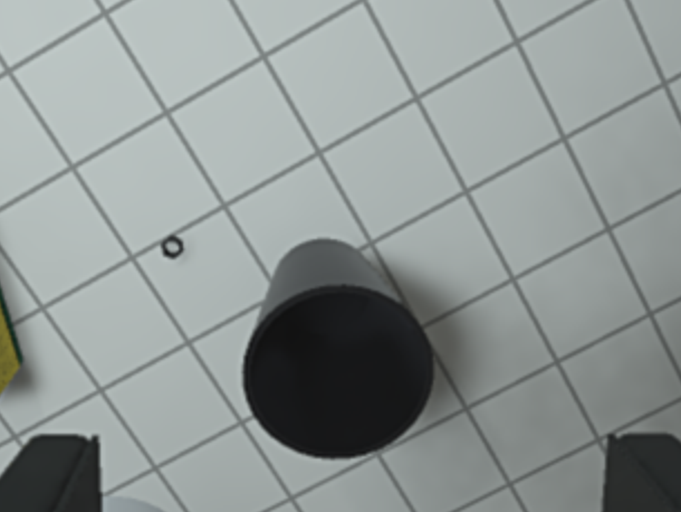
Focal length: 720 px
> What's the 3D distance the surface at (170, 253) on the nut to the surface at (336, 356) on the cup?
9.2 cm
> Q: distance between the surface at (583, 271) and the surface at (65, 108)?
26.1 cm
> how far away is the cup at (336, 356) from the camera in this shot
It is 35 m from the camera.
It looks closer to 34.6 cm, so I'd double-check that 35 m.
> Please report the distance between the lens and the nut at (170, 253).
34.2 cm
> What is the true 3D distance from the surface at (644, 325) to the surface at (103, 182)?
27.6 cm
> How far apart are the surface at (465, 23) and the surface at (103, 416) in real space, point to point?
26.2 cm
